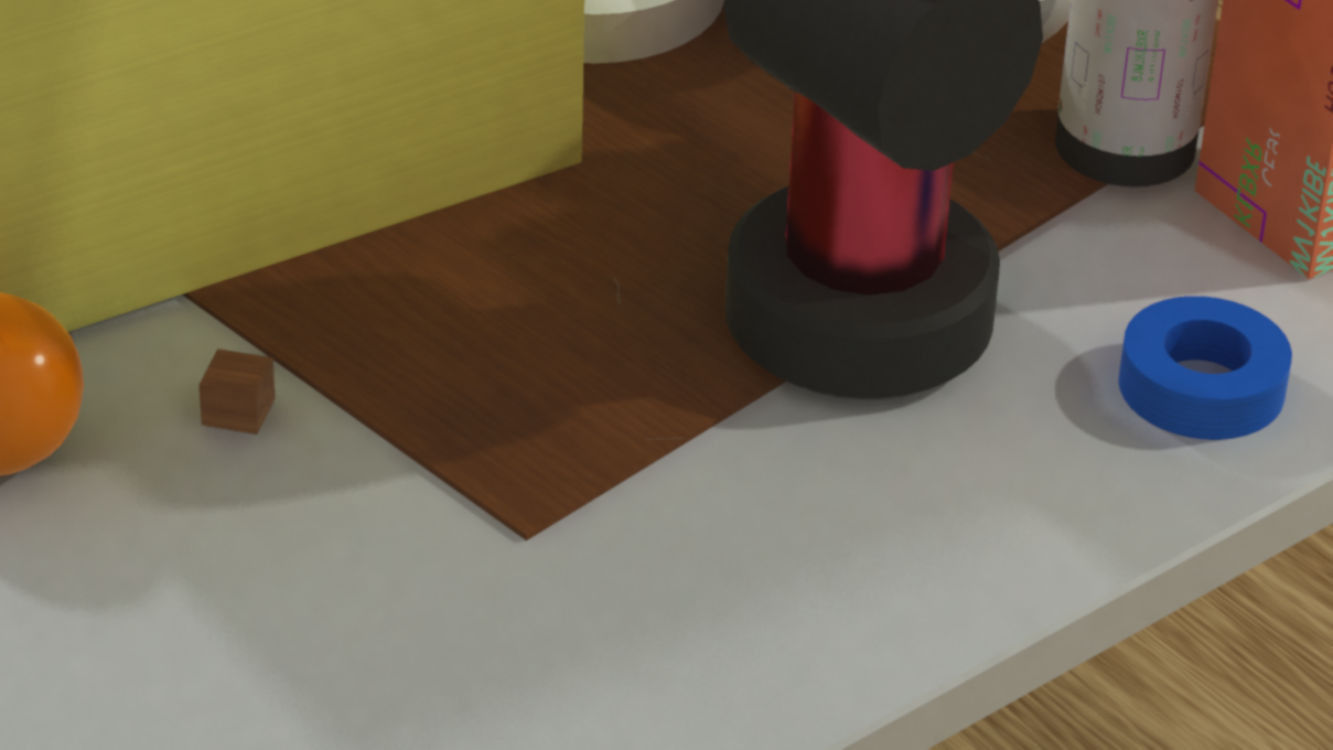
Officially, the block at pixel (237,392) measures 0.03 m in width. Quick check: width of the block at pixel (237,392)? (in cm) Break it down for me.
True span ≈ 3.0 cm (as stated)
There's nothing to calculate: the width is 3.0 cm.
